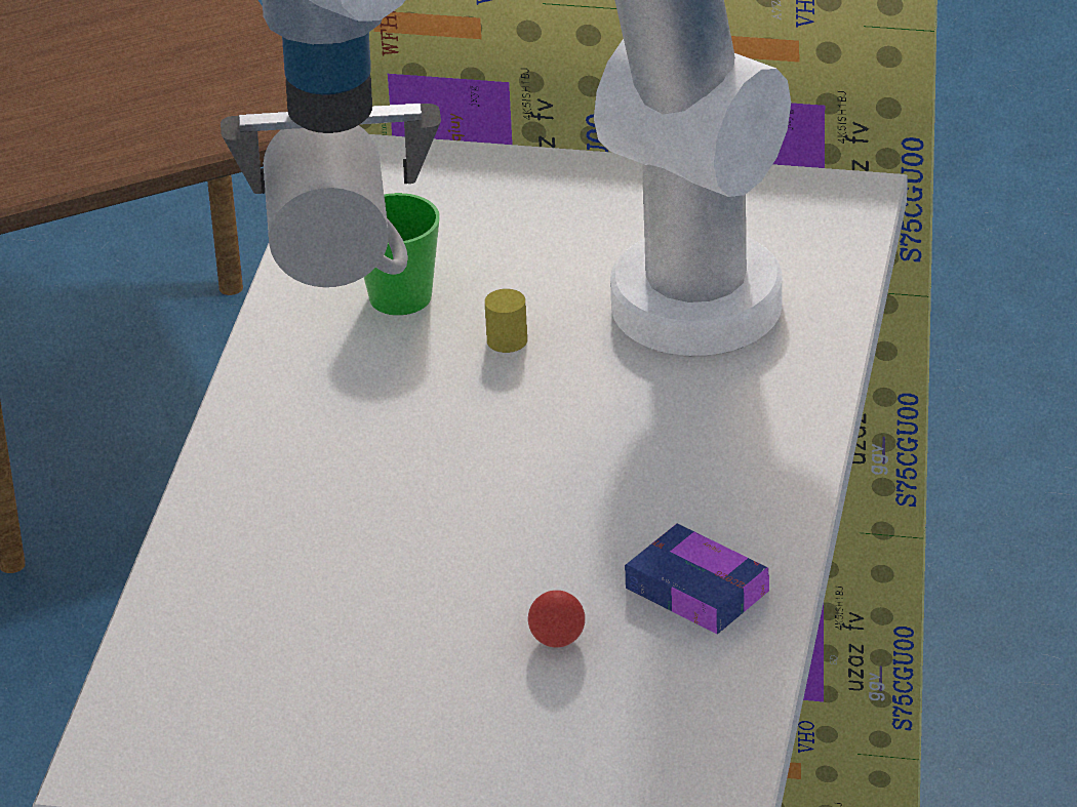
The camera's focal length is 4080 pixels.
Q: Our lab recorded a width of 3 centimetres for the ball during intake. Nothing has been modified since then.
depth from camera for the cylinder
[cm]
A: The depth is 239 cm.
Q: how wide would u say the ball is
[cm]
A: 3 cm wide.
